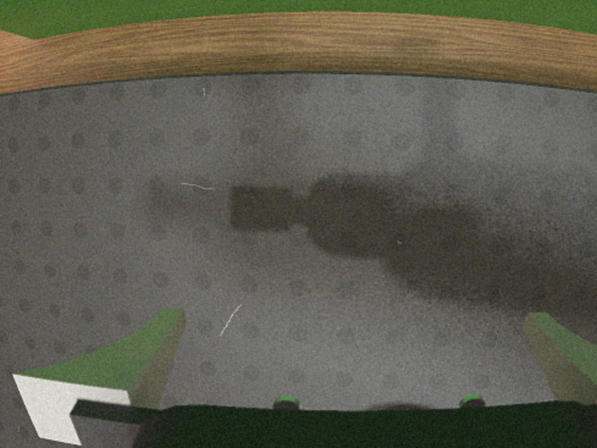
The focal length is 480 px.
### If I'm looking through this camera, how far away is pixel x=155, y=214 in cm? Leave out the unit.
24.7

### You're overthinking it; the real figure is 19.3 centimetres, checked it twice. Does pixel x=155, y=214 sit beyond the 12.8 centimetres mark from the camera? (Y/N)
Y

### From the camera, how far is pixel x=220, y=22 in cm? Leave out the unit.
81.4

